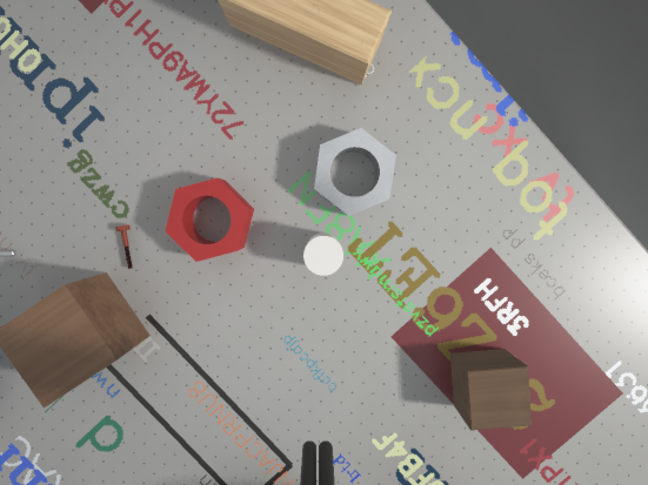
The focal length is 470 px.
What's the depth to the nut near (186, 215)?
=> It's roughly 9.5 in from the lens.
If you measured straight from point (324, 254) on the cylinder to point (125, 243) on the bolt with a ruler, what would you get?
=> Looks like 4.4 in.
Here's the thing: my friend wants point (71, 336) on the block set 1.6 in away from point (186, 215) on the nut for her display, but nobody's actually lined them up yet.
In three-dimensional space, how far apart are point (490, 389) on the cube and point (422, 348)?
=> Roughly 1.7 in.
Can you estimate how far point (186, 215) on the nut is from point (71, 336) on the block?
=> 3.1 in or so.
